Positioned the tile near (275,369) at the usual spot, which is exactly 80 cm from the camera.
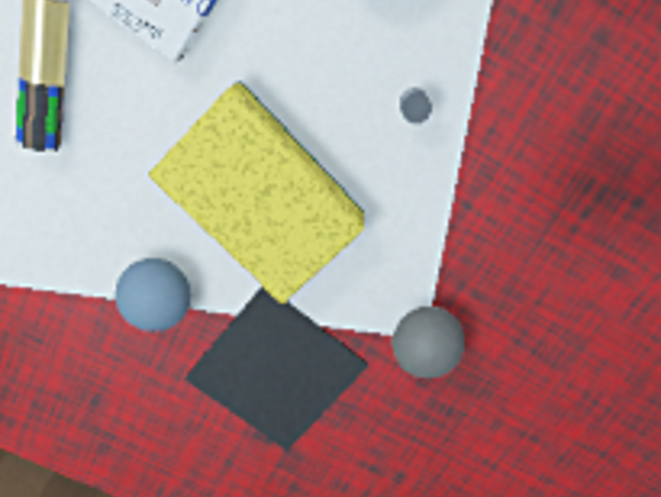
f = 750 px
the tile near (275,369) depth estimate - 80 cm
